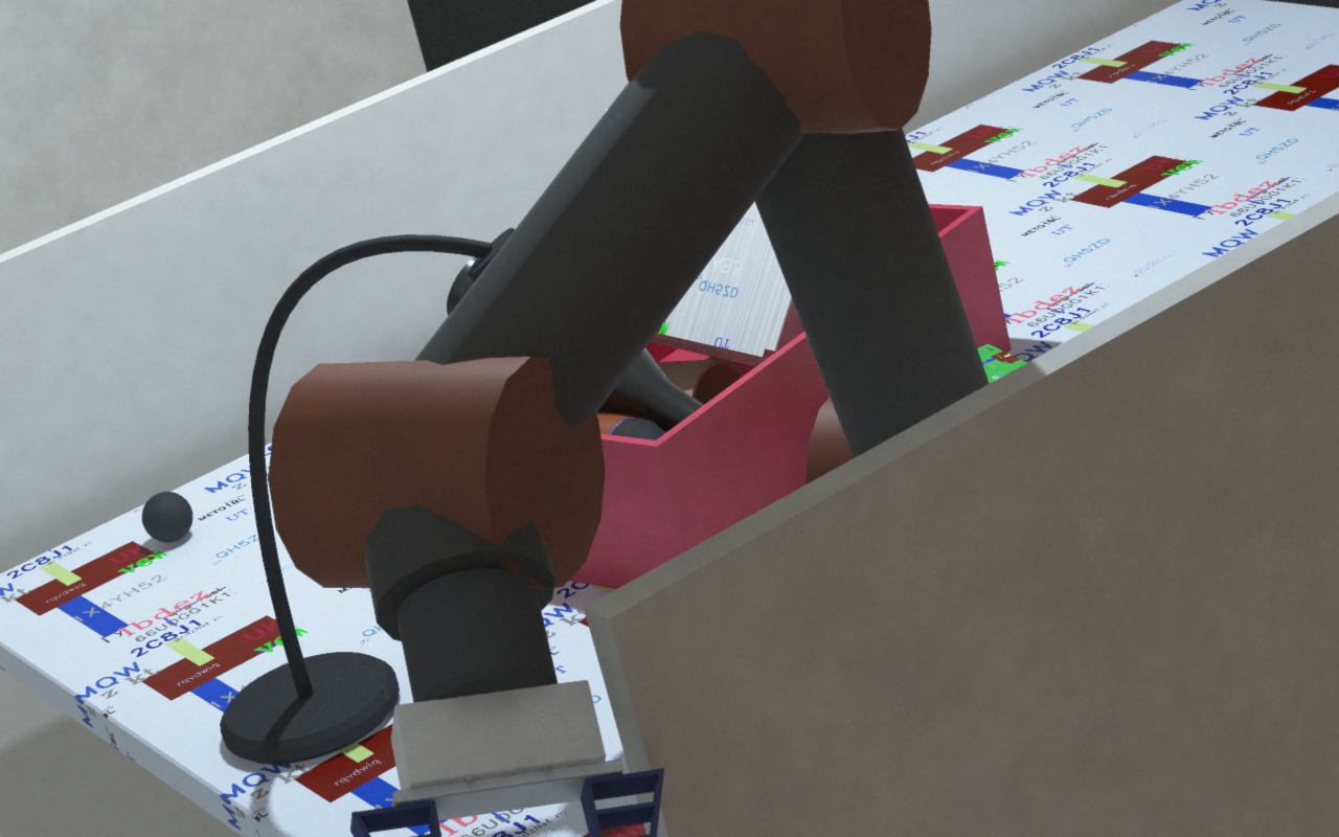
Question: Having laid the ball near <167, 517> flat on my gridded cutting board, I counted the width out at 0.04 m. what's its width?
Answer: 0.04 m.

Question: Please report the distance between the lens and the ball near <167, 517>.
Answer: About 2.26 m.

